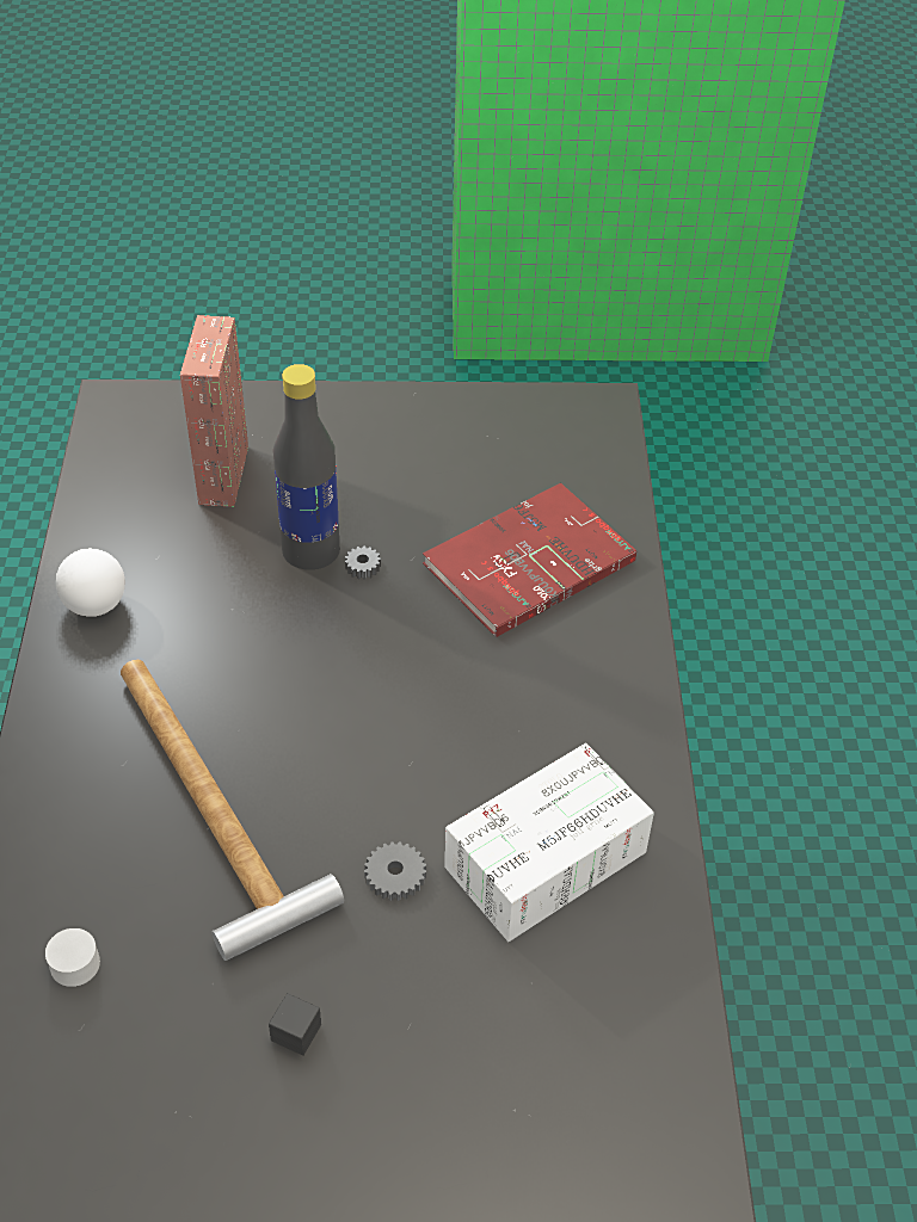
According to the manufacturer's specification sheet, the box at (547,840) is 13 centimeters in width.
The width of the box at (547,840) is 13 centimeters.
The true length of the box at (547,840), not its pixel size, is 20 centimeters.
